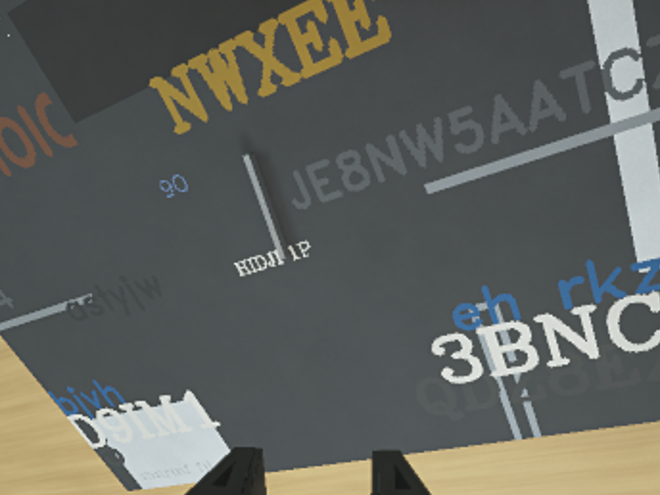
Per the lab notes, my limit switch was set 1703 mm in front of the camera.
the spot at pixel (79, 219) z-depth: 213 mm
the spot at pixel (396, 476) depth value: 98 mm
